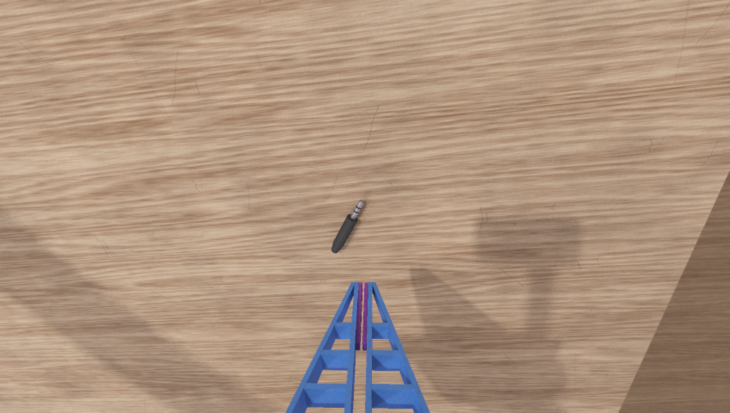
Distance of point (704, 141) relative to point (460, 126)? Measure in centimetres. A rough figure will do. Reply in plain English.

Looks like 13 cm.

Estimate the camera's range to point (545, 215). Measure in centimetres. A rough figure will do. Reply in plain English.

Maybe 21 cm.

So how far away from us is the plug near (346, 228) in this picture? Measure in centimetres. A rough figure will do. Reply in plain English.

Roughly 21 cm.

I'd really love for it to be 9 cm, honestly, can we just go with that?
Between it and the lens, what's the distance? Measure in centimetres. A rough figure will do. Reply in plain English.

Roughly 21 cm from the viewpoint.

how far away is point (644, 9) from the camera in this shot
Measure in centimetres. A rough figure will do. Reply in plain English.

About 15 cm.

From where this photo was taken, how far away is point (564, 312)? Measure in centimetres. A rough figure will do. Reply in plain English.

Around 25 cm.

